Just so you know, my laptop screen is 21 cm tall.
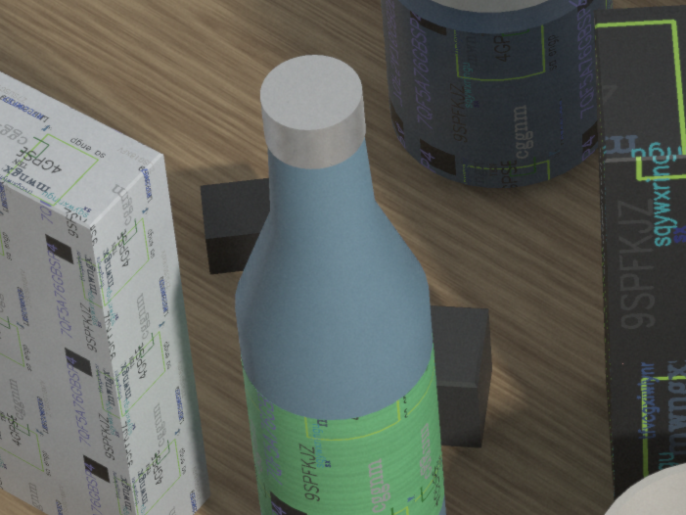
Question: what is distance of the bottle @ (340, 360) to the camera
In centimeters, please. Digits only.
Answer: 139

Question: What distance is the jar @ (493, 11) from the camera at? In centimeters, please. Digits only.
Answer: 155

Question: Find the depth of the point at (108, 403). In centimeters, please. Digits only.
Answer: 146

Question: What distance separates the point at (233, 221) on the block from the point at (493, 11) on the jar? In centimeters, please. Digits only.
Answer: 12

